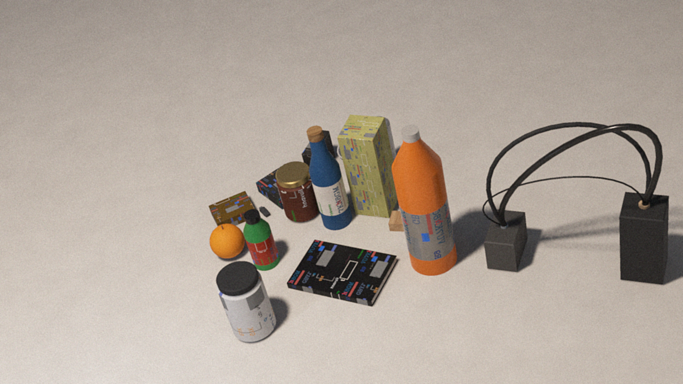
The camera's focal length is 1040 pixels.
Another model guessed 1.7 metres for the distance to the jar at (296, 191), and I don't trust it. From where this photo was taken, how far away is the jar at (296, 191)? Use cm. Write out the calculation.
Actual size ≈ 12.3 cm
Edges: (289, 162), (303, 221)
Size in pixels = √((303 − 289)² + (221 − 162)²) = 61 px
Distance = focal length × actual size / size in pixels = 1040 × 12.3 / 61 = 209.7 cm
